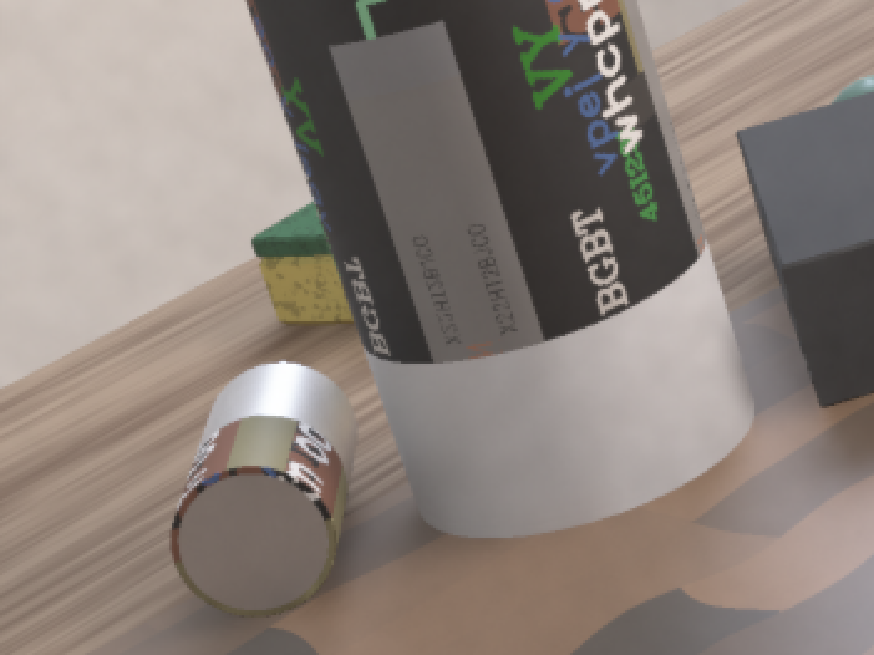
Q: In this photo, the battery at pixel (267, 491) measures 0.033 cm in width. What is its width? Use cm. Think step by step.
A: 0.033 cm can't be right, so I'll go by the picture.
Distance from the camera ~ 53.6 cm
Edge pixels: (192, 464), (343, 515)
Size in the image = sqrt((343 - 192)**2 + (515 - 464)**2) = 159 px
Focal length ~ 2640 px
Actual size = distance from the camera * size in the image / focal length = 53.6 * 159 / 2640 = 3.2 cm
